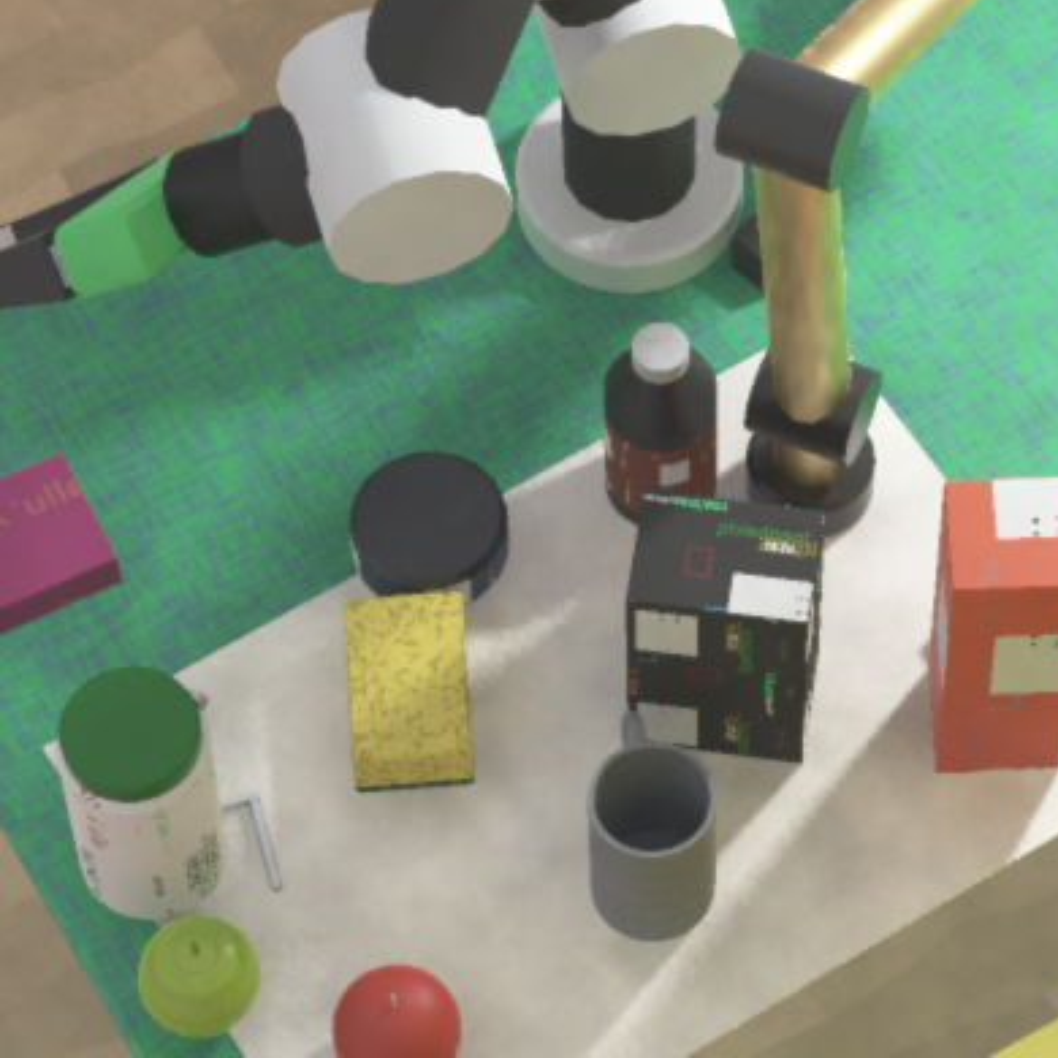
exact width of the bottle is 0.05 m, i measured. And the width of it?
0.05 m.
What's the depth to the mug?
2.31 m.
